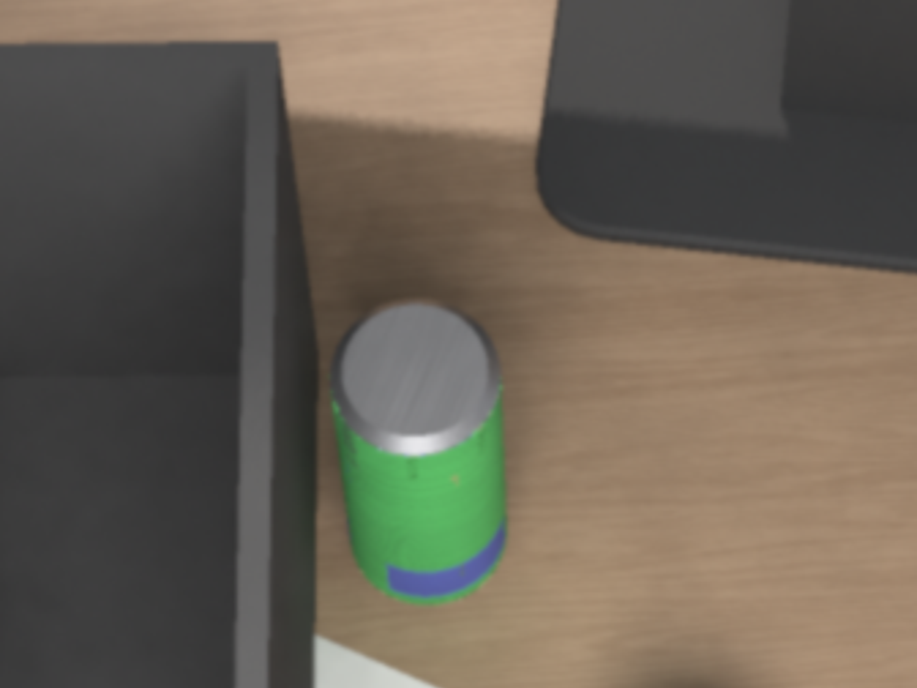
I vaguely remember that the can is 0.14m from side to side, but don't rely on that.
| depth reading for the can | 1.33m |
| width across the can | 0.05m |
